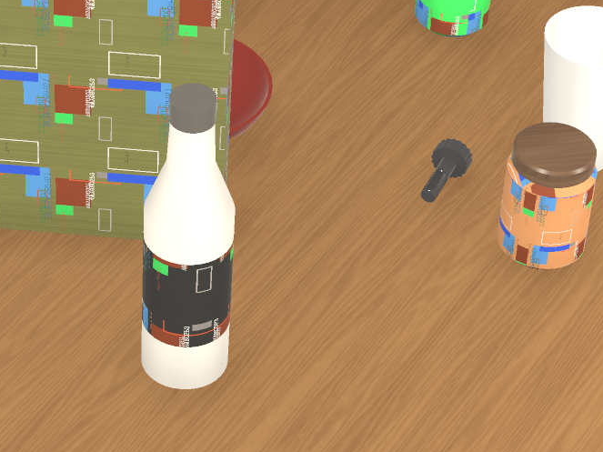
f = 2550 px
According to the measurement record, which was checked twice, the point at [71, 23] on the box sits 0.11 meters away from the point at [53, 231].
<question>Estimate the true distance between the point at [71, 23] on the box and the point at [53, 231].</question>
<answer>0.11 meters.</answer>
